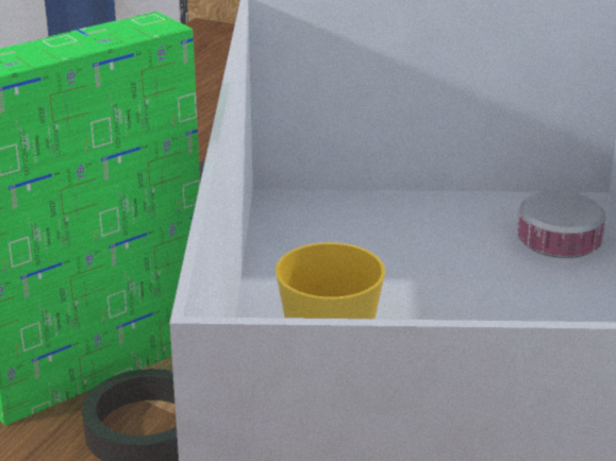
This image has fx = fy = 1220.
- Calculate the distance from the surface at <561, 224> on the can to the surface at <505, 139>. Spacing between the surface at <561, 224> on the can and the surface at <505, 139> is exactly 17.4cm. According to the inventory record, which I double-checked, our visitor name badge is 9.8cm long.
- In the real scene, the surface at <561, 224> on the can and the surface at <505, 139> are separated by 17.4cm, point to point.
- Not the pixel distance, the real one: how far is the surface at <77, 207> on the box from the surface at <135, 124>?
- Taking depth into account, the surface at <77, 207> on the box and the surface at <135, 124> are 9.3cm apart.
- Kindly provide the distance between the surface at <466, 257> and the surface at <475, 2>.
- The 3D distance between the surface at <466, 257> and the surface at <475, 2> comes to 30.7cm.
